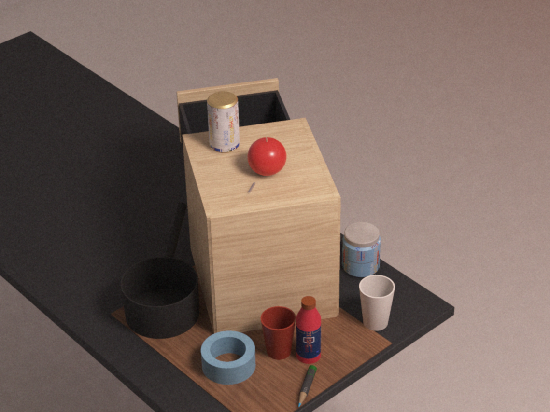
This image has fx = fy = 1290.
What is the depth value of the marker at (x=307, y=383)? Around 2.68 m.
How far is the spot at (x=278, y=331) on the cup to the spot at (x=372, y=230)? Around 0.39 m.
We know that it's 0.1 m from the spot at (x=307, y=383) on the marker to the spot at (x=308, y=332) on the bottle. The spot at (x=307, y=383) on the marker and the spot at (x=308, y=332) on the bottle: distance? 0.1 m.
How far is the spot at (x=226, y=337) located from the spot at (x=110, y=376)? Around 1.12 m.
